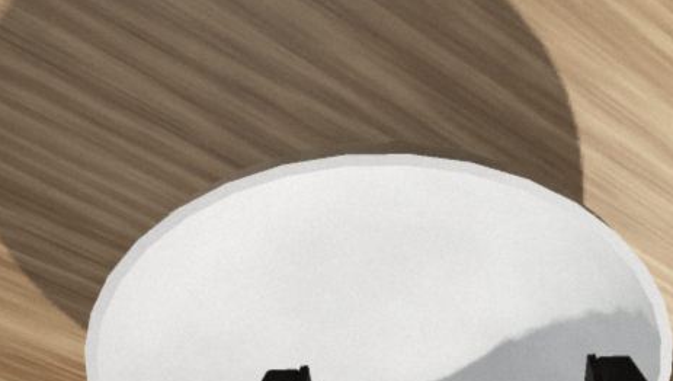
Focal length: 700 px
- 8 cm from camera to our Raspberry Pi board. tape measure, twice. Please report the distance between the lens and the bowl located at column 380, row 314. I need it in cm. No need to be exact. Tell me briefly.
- It's roughly 23 cm from the lens.
